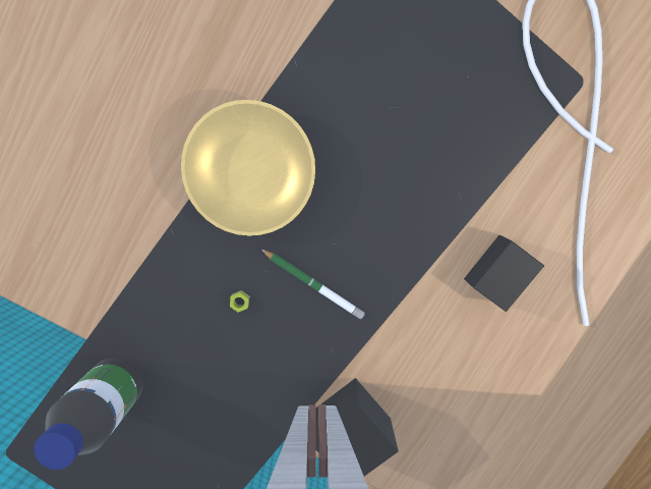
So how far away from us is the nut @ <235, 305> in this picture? 45.2 cm
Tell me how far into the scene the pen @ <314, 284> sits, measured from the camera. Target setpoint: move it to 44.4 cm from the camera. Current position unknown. 44.5 cm
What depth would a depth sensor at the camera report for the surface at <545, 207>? 44 cm
